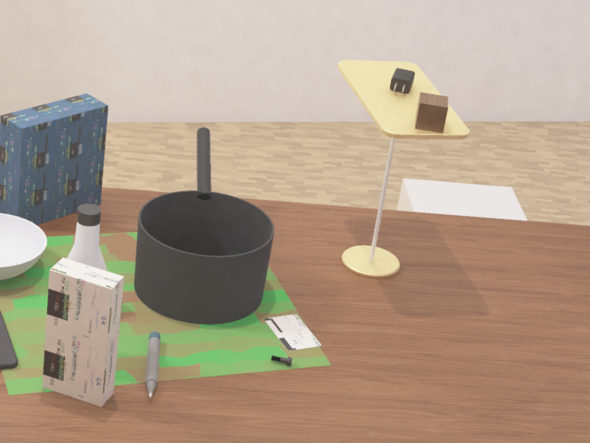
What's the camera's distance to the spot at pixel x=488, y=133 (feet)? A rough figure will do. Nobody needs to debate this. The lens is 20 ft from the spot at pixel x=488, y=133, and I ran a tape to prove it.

20

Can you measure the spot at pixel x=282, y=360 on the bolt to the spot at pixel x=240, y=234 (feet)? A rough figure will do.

1

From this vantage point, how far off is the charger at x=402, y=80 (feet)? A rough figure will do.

8

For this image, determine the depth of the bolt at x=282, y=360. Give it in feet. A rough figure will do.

8

